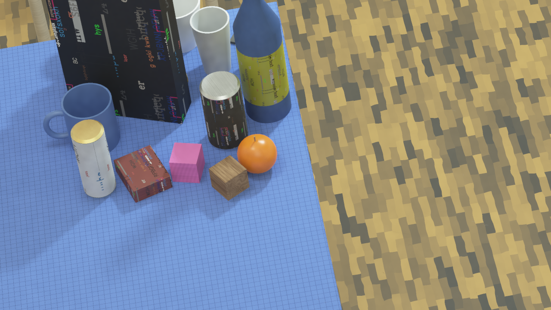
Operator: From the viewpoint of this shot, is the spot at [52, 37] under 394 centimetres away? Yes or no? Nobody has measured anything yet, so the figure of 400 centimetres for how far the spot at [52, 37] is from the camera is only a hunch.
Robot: no
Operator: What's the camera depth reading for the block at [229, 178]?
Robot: 348 centimetres
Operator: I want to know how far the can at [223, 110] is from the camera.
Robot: 351 centimetres
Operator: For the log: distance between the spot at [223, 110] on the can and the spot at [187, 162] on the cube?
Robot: 10 centimetres
